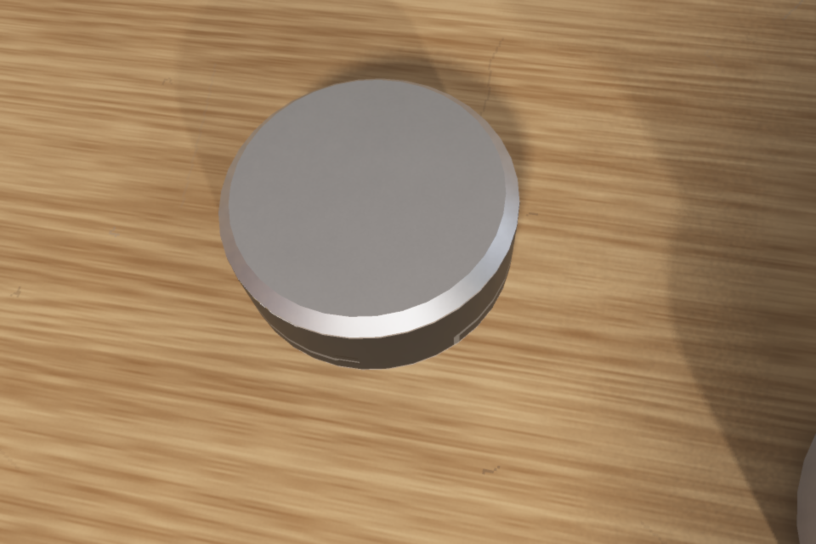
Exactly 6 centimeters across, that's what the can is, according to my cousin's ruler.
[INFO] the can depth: 14 centimeters
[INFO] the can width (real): 6 centimeters
